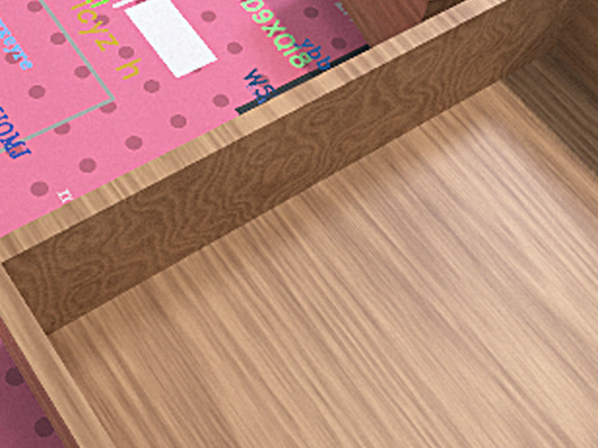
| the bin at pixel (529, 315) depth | 24.6 cm. |
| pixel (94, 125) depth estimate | 26.1 cm. |
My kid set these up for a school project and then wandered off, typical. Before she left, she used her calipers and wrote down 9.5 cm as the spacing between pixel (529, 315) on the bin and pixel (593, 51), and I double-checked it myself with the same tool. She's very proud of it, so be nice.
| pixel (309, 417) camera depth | 22.2 cm. |
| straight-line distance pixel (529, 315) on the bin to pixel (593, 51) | 9.5 cm. |
